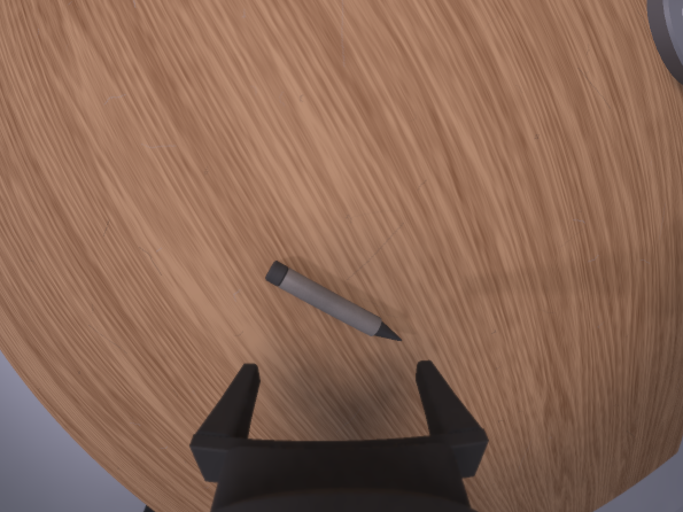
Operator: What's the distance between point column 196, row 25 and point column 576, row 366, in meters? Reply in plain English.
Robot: Around 0.346 m.
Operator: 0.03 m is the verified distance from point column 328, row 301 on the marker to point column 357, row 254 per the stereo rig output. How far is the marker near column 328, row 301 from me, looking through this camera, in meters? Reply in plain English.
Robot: The depth is 0.193 m.
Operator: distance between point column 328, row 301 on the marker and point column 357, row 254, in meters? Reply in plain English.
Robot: It comes to 0.03 m.
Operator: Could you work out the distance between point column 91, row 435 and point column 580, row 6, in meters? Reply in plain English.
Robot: It comes to 0.505 m.
